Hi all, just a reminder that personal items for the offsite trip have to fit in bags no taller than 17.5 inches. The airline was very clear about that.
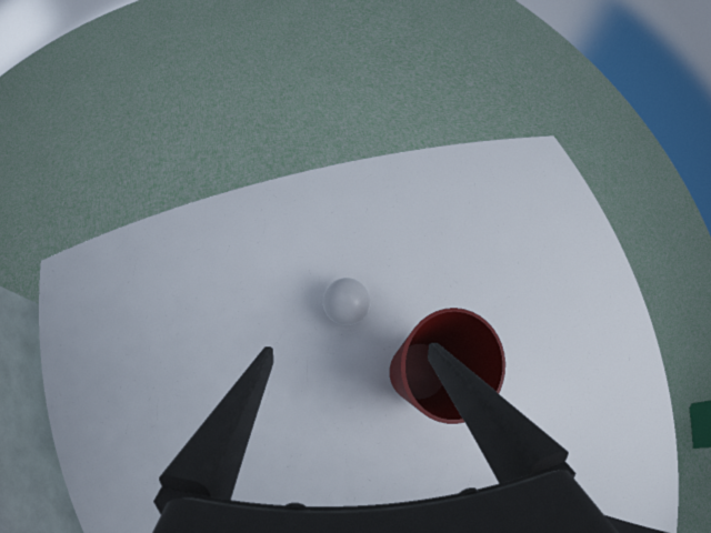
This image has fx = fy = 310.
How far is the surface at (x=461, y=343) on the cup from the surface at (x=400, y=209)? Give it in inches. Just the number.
6.5
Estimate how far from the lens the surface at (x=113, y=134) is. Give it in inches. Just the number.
51.4
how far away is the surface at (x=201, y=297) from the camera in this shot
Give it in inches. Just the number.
11
